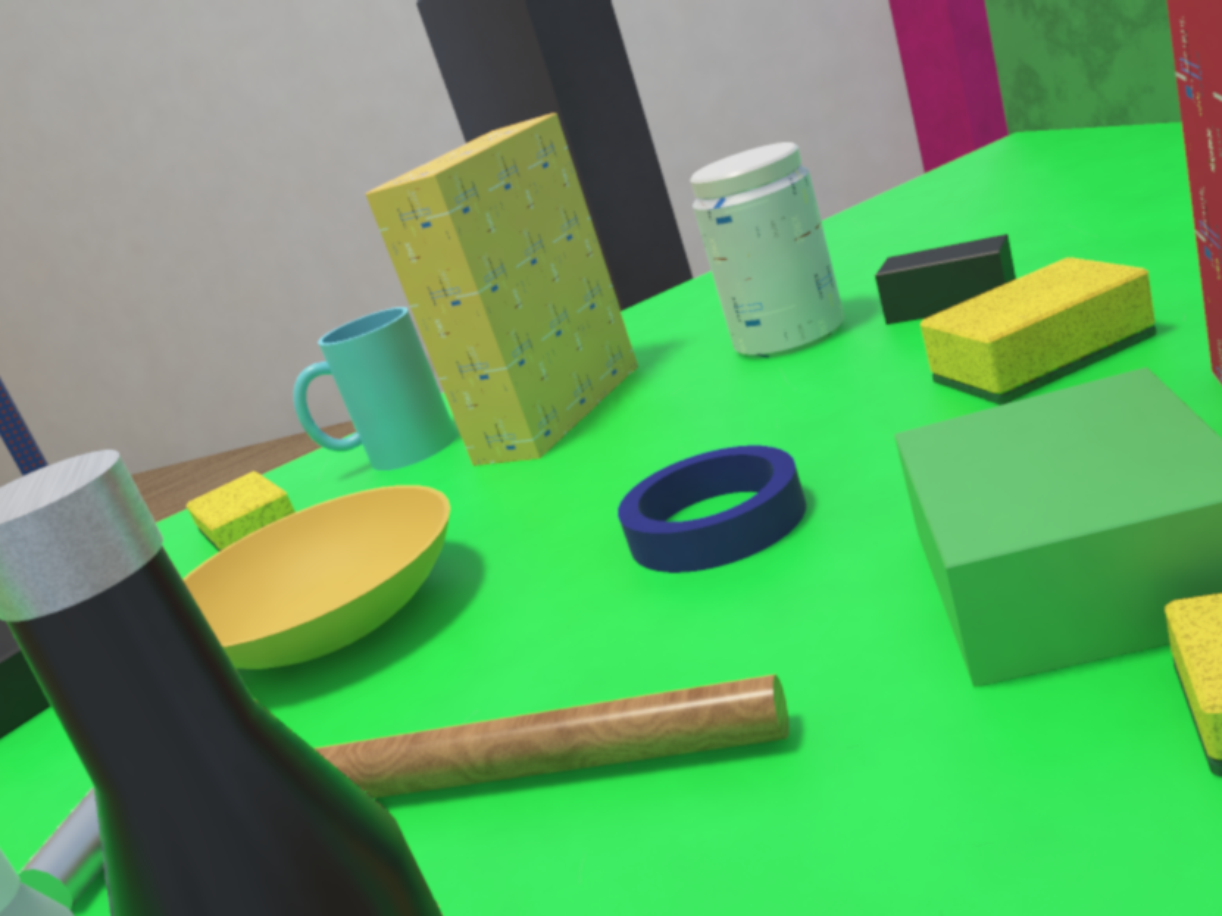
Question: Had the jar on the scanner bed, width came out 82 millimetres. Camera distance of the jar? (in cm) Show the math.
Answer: Real size ≈ 8.2 cm (given)
Edges: (710, 268), (823, 236)
Size in pixels = √((823 − 710)² + (268 − 236)²) = 117 px
Focal length ≈ 1210 px
Depth = focal length × real size / size in pixels = 1210 × 8.2 / 117 = 84.8 cm
